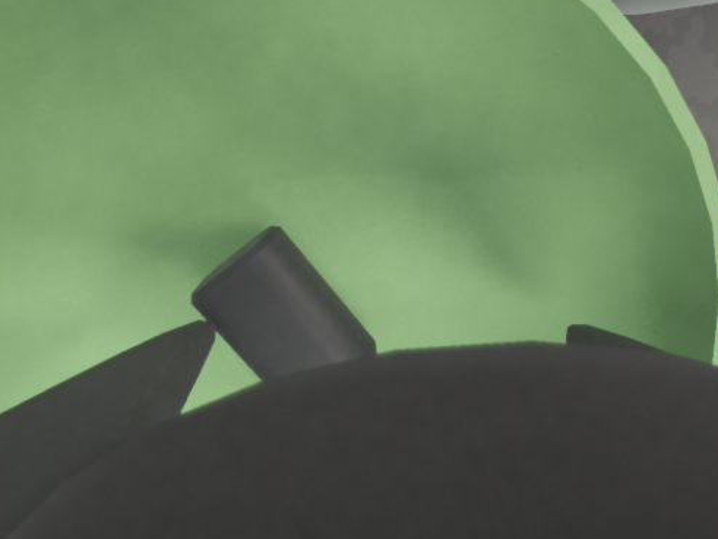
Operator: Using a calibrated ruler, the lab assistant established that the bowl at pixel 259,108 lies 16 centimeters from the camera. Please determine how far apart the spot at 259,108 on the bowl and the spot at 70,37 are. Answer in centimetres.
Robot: About 5.7 centimeters
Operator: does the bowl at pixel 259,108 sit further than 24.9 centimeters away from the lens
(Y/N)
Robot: N
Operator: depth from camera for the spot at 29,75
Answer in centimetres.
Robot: About 12.8 centimeters
